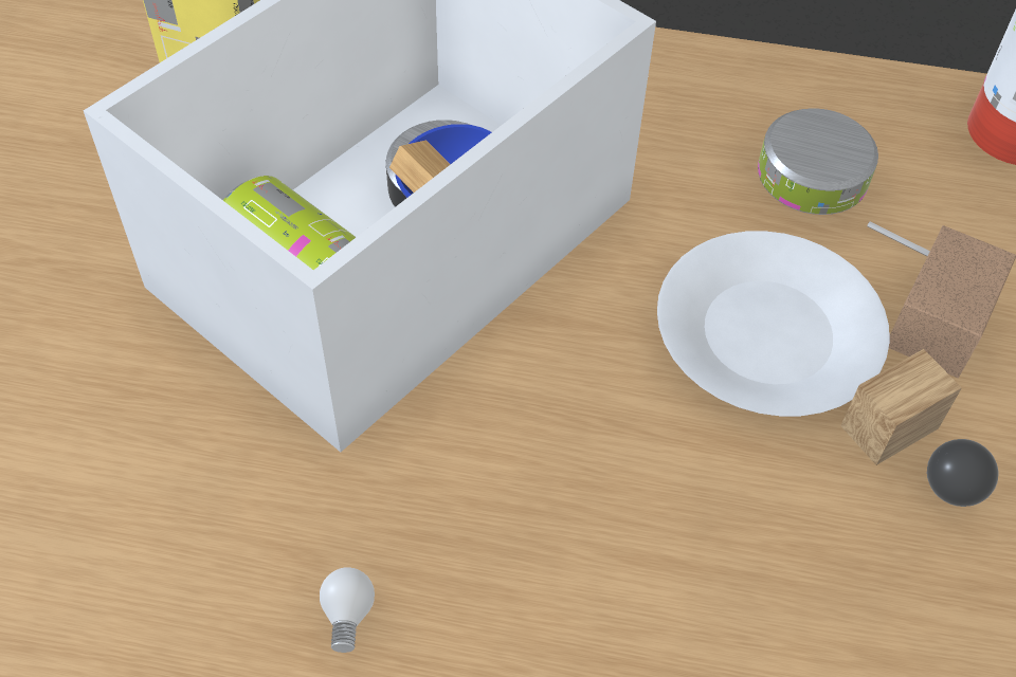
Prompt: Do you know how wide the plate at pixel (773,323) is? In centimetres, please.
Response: 15.8 centimeters

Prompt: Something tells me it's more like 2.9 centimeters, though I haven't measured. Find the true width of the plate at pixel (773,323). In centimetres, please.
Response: 15.8 centimeters

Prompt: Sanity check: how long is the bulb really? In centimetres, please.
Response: 4.7 centimeters

